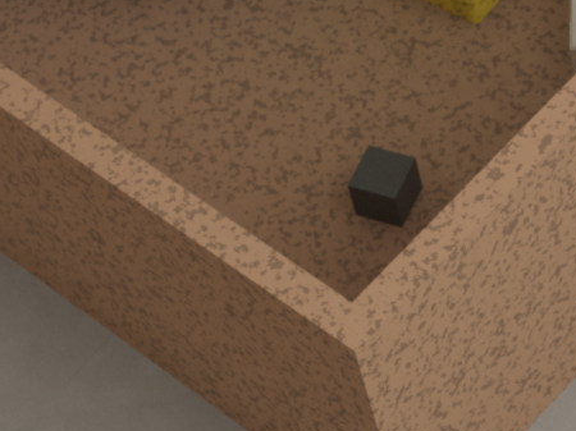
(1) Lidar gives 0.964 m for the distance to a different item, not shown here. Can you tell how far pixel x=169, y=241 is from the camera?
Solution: Approximately 0.899 m
